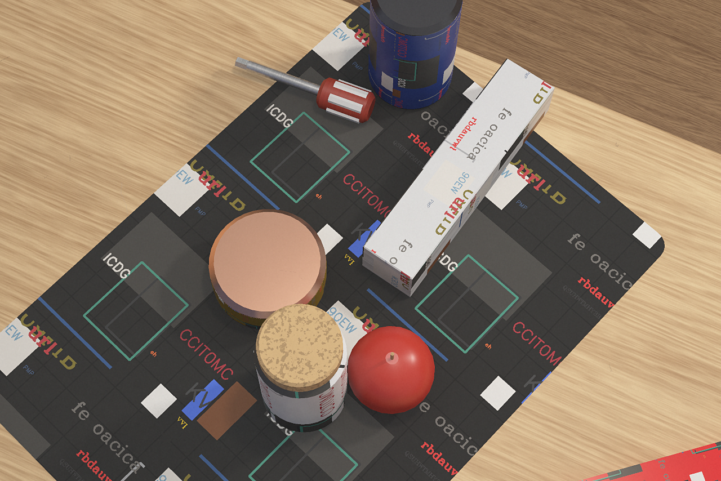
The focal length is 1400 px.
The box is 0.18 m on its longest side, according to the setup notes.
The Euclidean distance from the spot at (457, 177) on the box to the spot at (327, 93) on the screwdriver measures 0.115 m.
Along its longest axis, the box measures 0.18 m.
